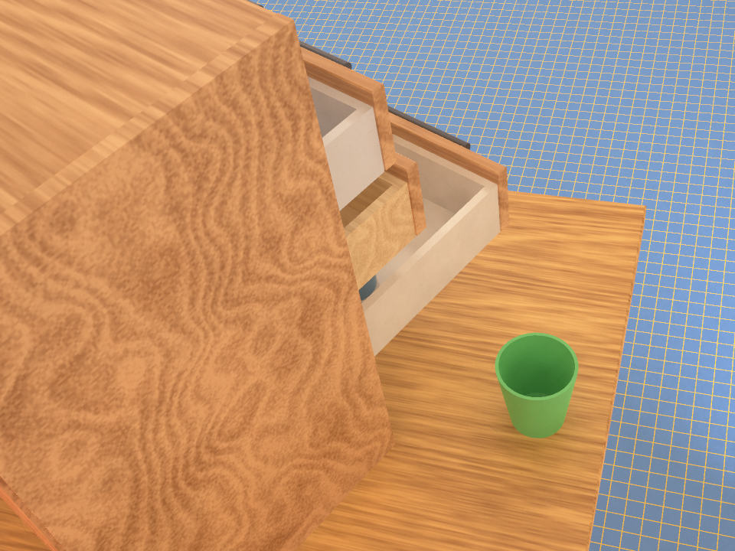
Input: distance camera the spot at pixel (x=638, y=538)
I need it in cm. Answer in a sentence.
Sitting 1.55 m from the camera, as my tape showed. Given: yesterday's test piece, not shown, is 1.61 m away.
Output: The range from the camera to the spot at pixel (x=638, y=538) is 155 centimeters.
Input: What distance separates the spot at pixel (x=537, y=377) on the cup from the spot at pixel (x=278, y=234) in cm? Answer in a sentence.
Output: The straight-line distance between the spot at pixel (x=537, y=377) on the cup and the spot at pixel (x=278, y=234) is 36.5 centimeters.
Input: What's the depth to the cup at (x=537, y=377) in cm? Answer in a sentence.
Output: The depth of the cup at (x=537, y=377) is 88.7 centimeters.
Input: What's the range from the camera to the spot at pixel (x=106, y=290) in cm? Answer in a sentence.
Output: The spot at pixel (x=106, y=290) sits 52.7 centimeters from the camera.
